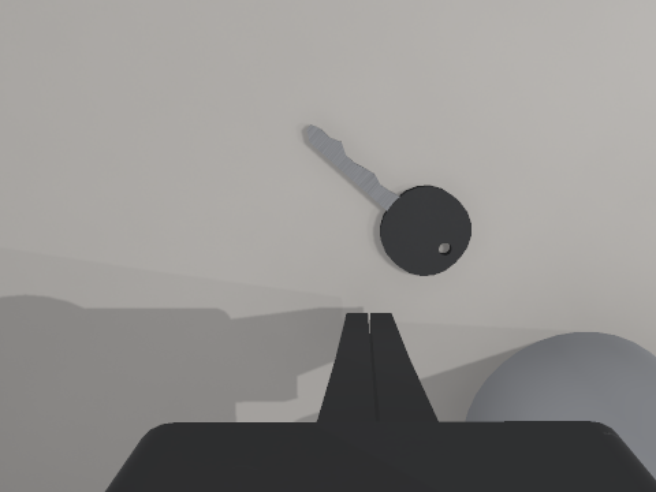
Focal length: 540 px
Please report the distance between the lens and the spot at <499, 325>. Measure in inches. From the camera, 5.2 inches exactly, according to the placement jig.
5.2 inches

